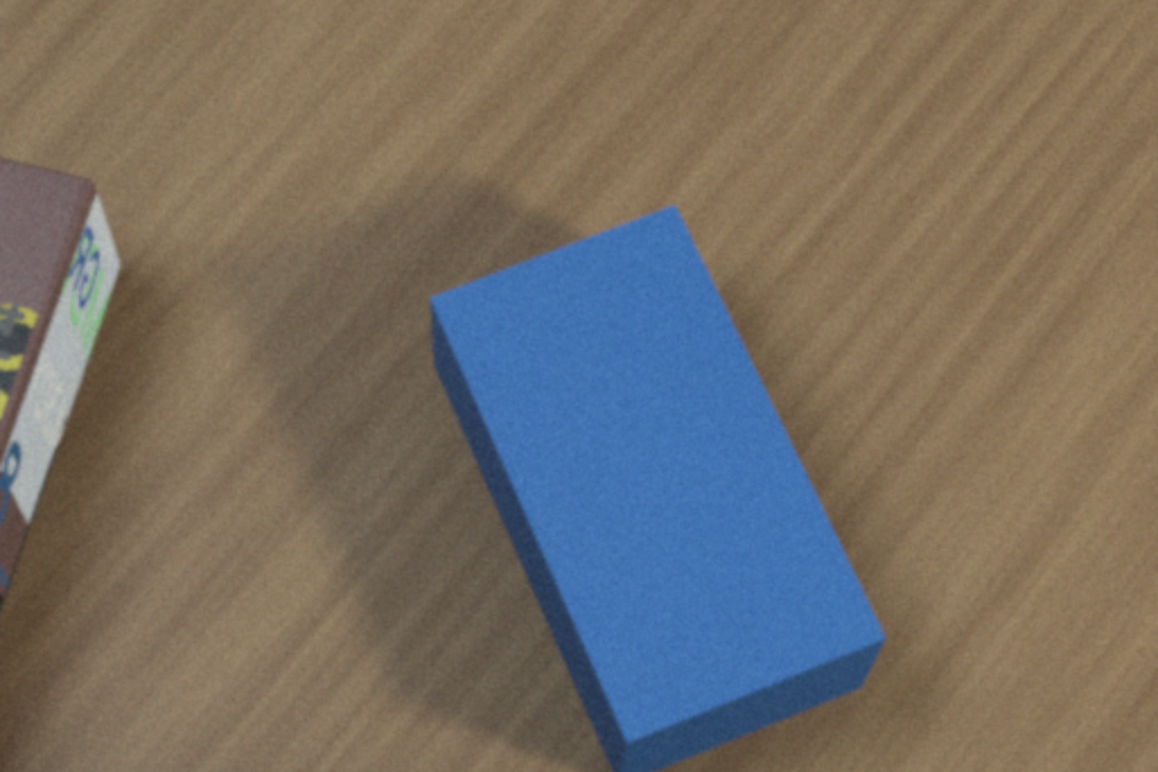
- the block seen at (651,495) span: 7 centimetres
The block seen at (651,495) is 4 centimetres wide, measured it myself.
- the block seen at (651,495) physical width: 4 centimetres
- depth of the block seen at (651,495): 34 centimetres
